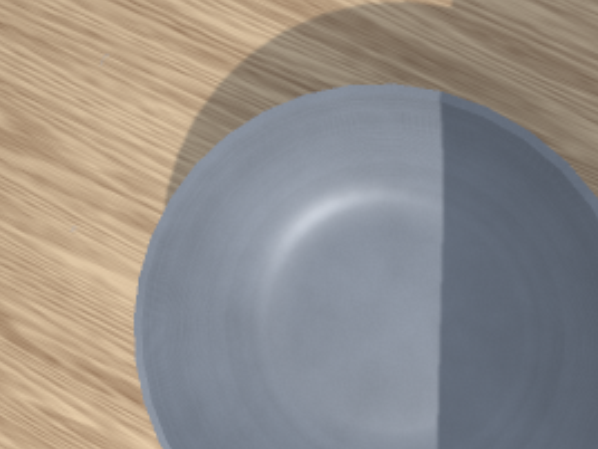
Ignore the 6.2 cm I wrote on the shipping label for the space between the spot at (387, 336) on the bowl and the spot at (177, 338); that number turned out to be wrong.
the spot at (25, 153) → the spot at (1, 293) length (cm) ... 5.8
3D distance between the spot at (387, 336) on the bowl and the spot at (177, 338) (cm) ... 7.5
